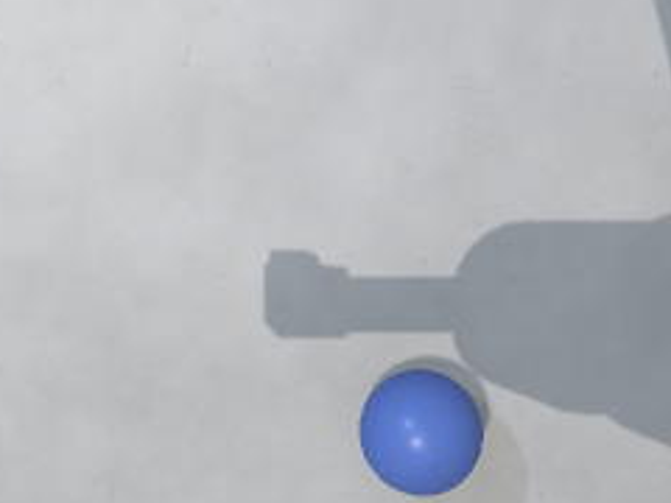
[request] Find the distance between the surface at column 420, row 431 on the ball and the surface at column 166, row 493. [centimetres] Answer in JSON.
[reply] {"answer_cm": 10.6}
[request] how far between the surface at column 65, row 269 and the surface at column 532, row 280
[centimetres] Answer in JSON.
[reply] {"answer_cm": 16.7}
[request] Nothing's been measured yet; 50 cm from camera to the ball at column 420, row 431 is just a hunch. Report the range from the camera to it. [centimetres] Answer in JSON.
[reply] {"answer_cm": 34}
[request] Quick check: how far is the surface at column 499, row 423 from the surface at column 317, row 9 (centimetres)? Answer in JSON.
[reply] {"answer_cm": 16.7}
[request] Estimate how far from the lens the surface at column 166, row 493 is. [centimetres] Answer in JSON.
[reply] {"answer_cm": 38.4}
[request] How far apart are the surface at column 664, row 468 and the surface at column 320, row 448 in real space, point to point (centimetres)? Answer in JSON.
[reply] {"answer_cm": 13.1}
